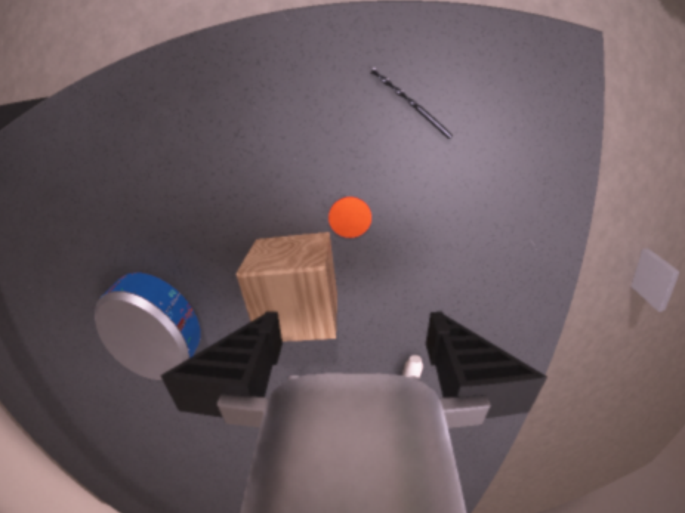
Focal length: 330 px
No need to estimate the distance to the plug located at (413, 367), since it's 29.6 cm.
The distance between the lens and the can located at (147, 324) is 24.2 cm.
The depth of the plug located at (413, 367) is 29.6 cm.
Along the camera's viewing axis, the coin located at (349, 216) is 24.3 cm out.
